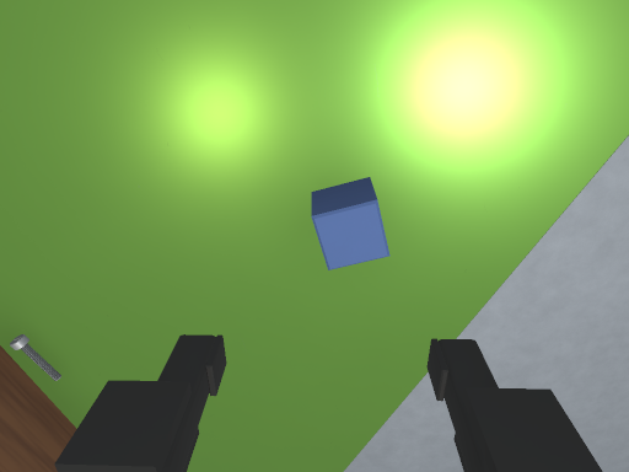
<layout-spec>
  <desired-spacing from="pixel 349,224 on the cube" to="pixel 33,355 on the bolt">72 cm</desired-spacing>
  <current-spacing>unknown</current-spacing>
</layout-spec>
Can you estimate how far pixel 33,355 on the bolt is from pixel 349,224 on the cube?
22.8 cm
